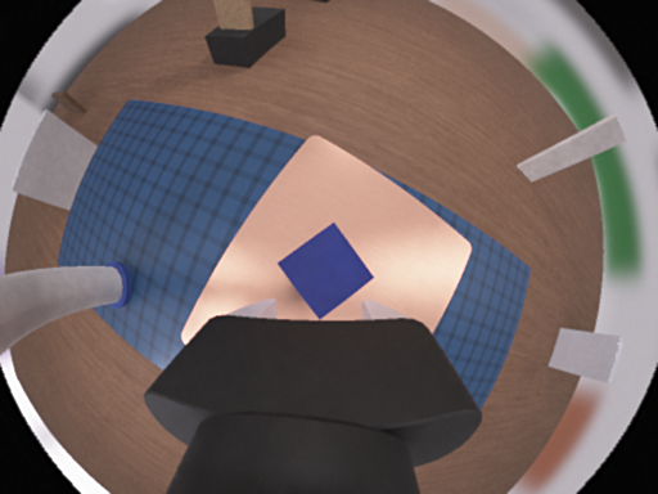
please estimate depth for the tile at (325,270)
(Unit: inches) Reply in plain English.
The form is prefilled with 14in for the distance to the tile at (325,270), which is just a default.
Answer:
It's 12.8in away.
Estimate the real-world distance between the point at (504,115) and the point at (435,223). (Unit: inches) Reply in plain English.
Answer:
~82in
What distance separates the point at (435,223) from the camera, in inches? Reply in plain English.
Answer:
14.2in or so.
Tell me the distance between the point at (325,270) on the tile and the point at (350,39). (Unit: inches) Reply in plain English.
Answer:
roughly 74.4in
